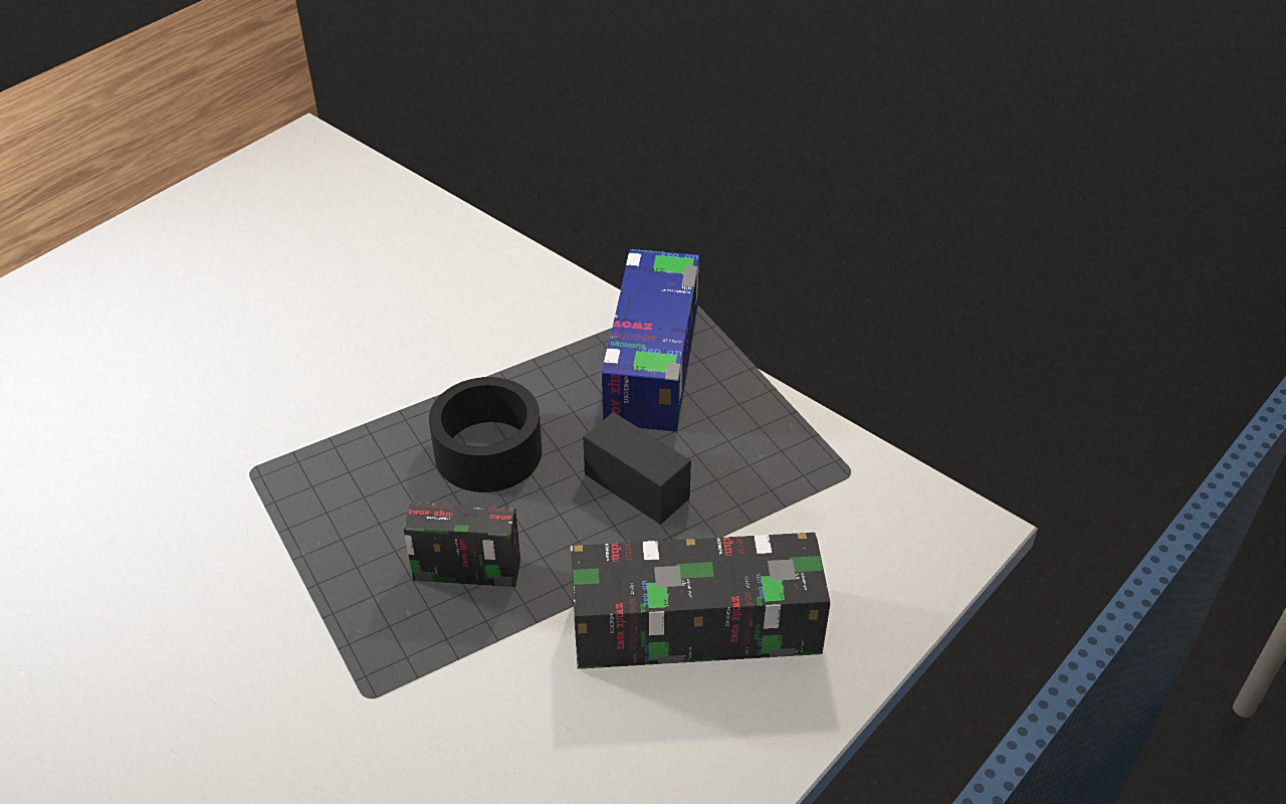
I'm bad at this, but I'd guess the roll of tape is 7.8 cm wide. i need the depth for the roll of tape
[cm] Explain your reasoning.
Actual size: about 9.4 cm
Edge pixels: (431, 438), (539, 430)
Apparent size = sqrt((539 - 431)^2 + (438 - 430)^2) = 108 px
Focal length: about 1380 px
Depth = focal length * actual size / apparent size = 1380 * 9.4 / 108 = 120.1 cm
